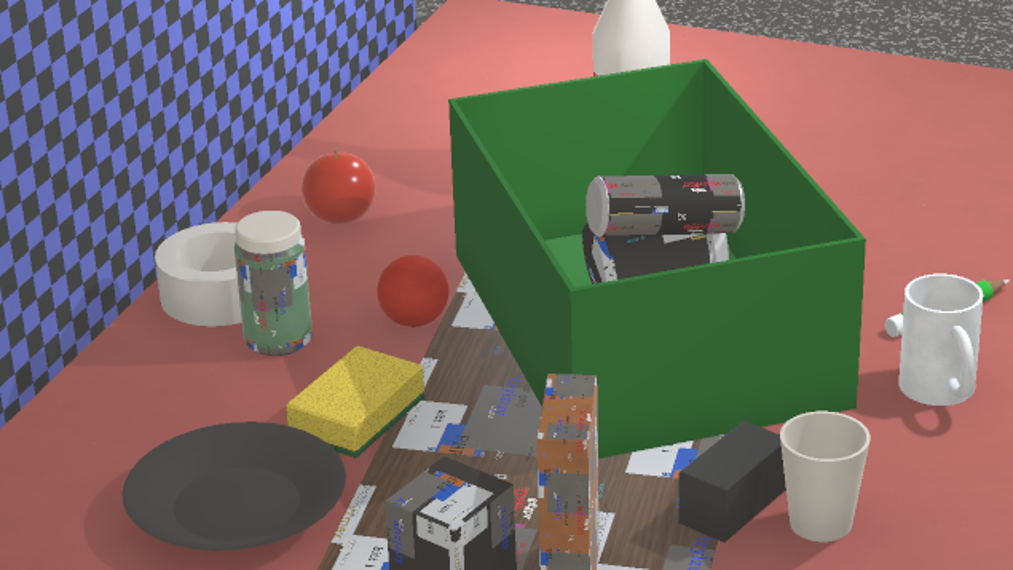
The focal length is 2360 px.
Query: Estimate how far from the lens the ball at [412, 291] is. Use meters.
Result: 2.17 m
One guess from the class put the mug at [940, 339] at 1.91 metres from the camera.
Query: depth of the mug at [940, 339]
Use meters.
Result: 2.04 m
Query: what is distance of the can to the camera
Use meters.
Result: 2.08 m
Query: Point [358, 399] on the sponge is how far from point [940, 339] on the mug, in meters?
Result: 0.51 m
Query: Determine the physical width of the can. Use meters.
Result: 0.05 m
